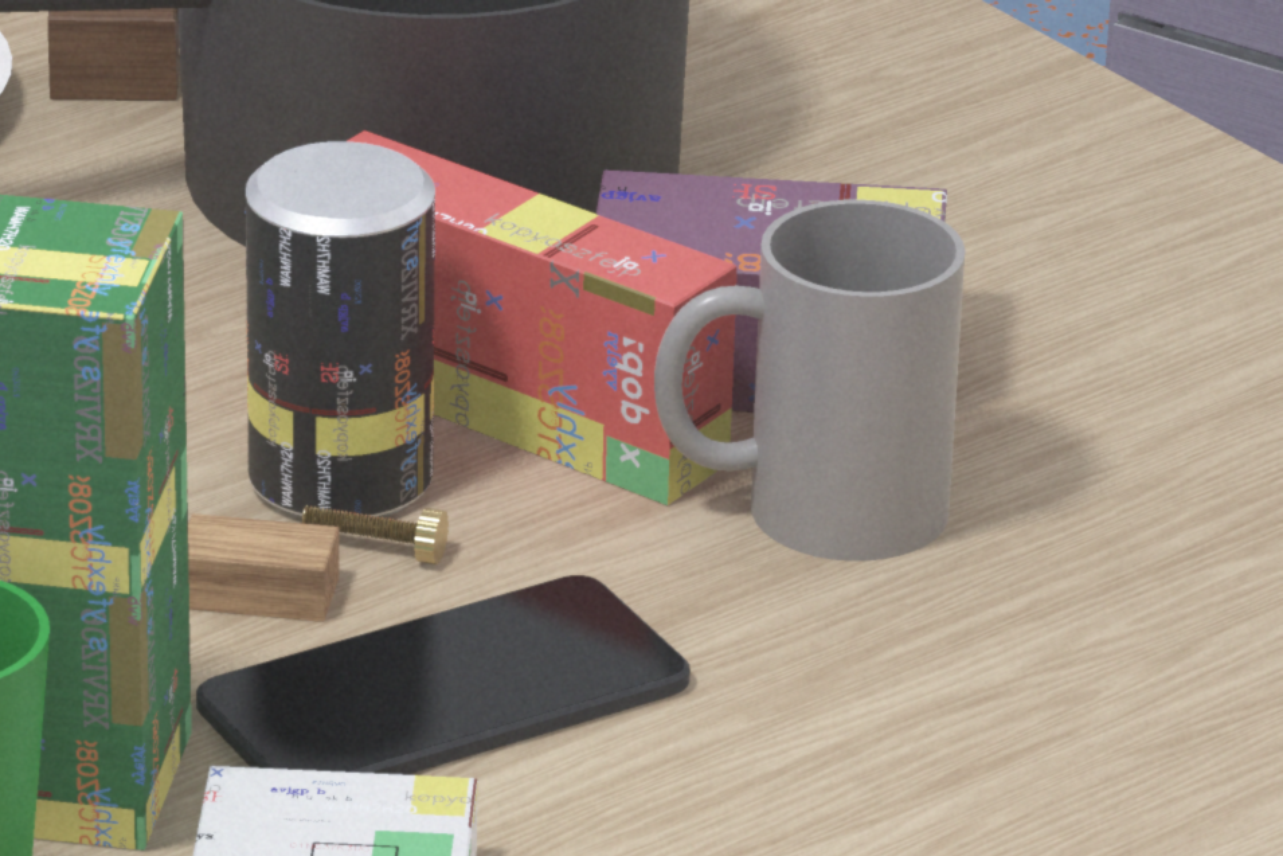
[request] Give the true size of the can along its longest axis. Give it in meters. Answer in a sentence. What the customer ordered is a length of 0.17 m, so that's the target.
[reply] The overall length of the can works out to 0.13 m.
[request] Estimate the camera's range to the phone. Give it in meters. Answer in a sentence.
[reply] Relative to the camera, the phone sits at a depth of 1.98 m.
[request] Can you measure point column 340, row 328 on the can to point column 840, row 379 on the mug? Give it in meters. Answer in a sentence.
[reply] Measured in 3D, the distance from point column 340, row 328 on the can to point column 840, row 379 on the mug is 0.17 m.
